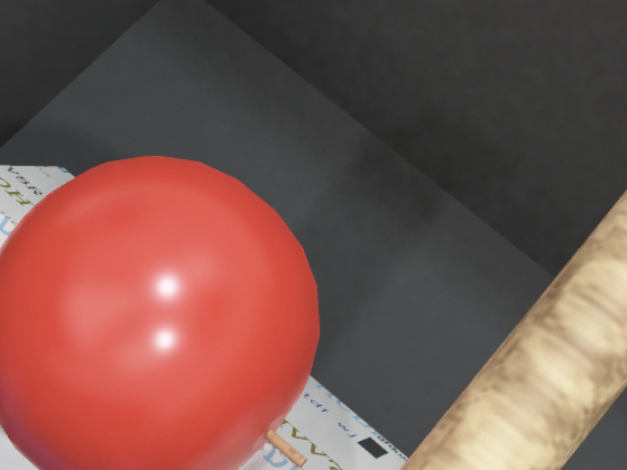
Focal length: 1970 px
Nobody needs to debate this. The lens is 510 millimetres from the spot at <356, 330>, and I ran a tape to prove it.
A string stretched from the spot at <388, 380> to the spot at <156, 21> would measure 121 millimetres.
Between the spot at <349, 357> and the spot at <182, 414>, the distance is 159 millimetres.
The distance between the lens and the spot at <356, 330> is 510 millimetres.
